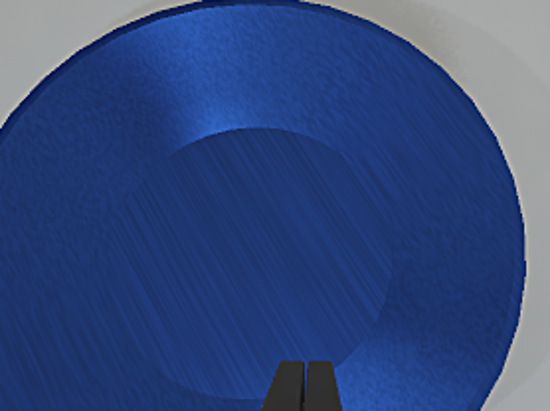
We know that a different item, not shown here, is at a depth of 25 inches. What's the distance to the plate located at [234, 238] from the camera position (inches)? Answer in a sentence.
Its depth is about 6.3 inches.

